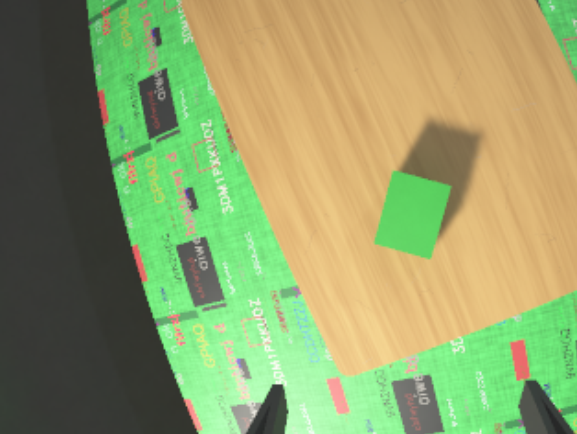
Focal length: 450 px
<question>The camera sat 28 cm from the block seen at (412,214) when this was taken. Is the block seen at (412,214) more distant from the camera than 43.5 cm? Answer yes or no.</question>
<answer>no</answer>
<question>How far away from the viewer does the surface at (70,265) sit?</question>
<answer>57 cm</answer>
